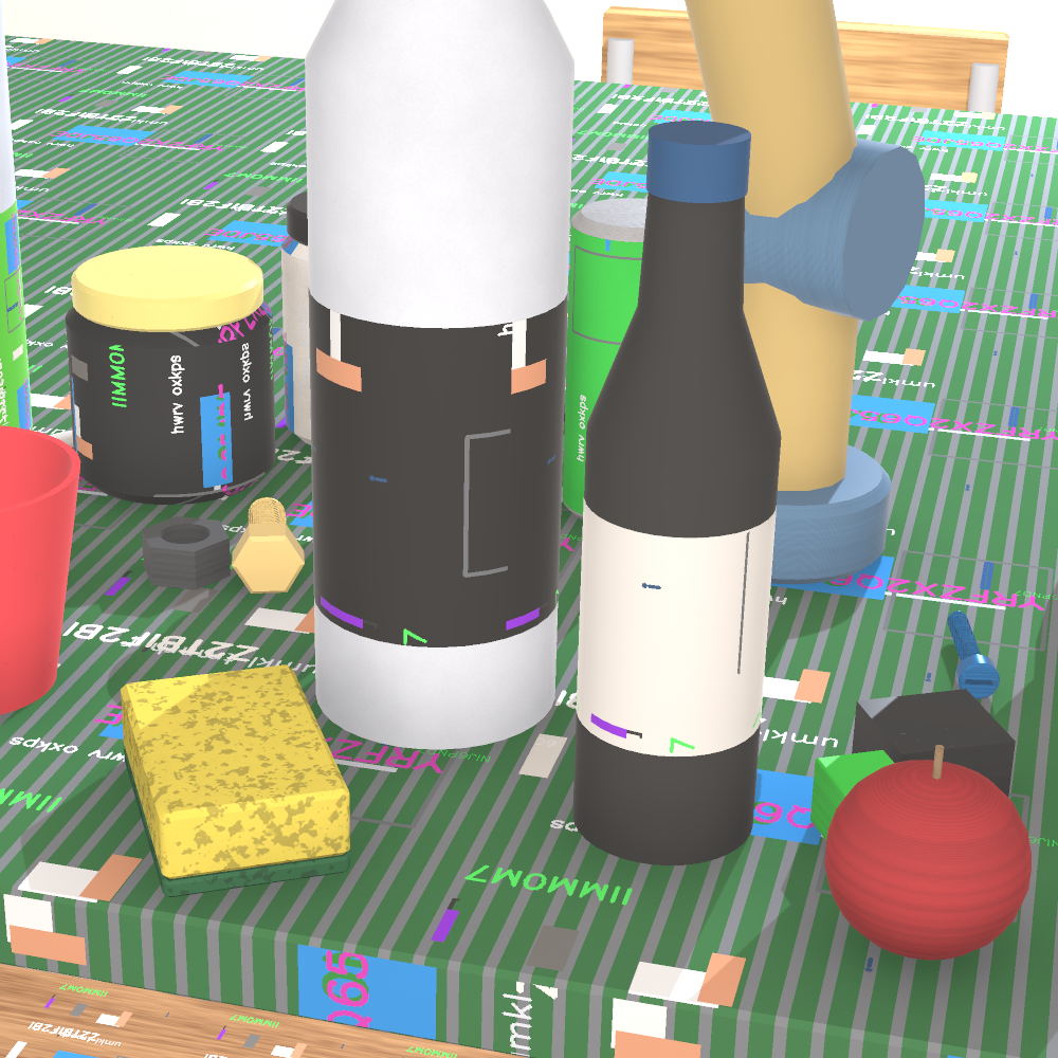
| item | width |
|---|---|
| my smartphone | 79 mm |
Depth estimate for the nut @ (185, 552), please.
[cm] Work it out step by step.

Real size ~ 3.4 cm
Edges: (143, 554), (229, 551)
Size in pixels = sqrt((229 - 143)**2 + (554 - 551)**2) = 86 px
Focal length ~ 2240 px
Distance from the camera = focal length * real size / size in pixels = 2240 * 3.4 / 86 = 88.6 cm
